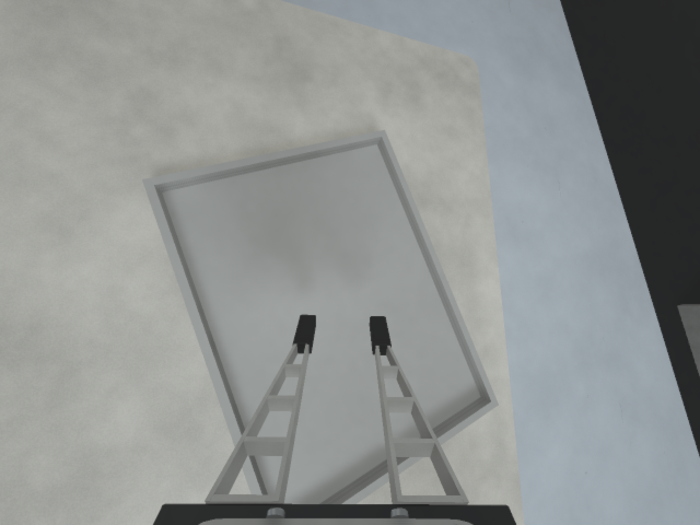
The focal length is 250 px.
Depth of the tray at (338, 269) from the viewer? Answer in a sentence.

The camera depth at the tray at (338, 269) is 19.1 centimetres.

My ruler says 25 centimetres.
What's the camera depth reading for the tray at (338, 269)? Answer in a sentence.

The tray at (338, 269) sits 25 centimetres from the camera.

